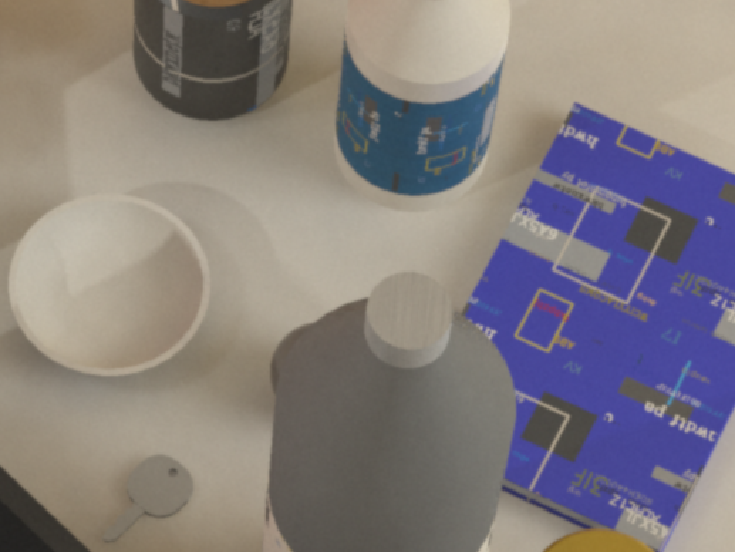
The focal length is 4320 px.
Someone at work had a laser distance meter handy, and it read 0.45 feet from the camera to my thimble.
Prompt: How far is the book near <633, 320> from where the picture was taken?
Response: 6 feet

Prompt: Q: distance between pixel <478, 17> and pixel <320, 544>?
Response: 0.9 feet

